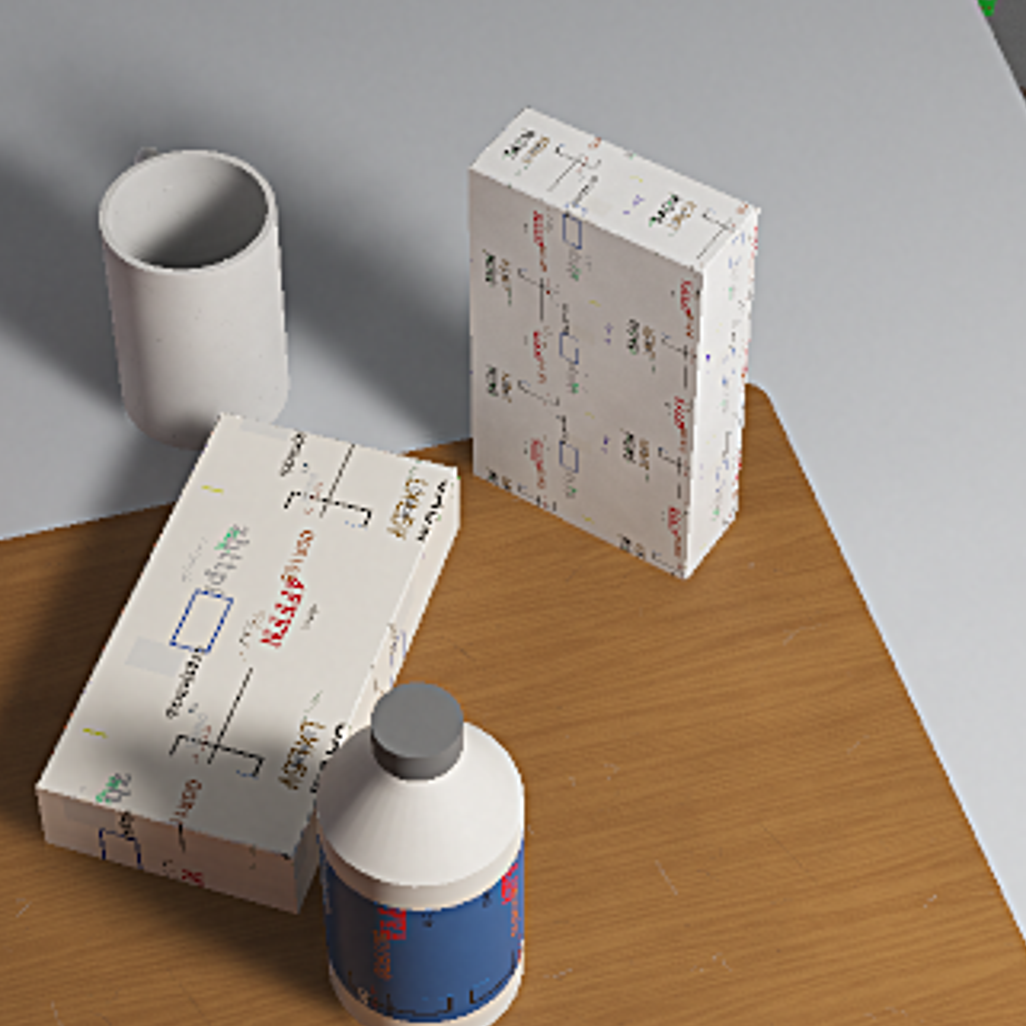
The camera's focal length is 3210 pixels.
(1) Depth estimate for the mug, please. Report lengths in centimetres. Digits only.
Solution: 125.8
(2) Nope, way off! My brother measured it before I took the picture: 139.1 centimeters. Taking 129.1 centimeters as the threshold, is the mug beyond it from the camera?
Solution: yep
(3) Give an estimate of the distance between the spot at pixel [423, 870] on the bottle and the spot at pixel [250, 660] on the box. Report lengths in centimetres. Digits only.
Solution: 18.3
